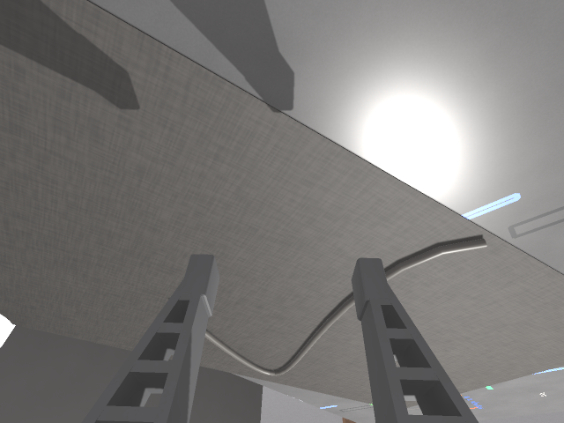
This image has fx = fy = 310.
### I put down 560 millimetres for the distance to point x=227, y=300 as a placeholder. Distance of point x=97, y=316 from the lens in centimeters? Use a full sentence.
Point x=97, y=316 has a depth from the camera of 30.7 cm.

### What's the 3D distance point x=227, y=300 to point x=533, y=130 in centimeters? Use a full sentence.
The vector from point x=227, y=300 to point x=533, y=130 has a length of 24.4 cm.

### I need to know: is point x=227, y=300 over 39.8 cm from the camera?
Nope

